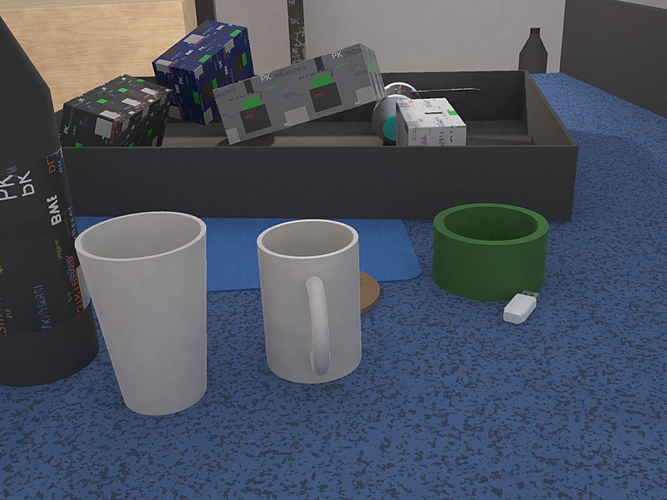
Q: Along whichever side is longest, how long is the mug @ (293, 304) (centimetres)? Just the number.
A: 11
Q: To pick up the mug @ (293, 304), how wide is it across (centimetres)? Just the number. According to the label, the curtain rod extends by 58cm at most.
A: 6.3
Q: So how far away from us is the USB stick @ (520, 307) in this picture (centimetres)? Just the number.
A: 54.2
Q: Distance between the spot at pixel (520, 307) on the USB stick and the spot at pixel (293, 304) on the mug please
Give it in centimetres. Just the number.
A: 18.5
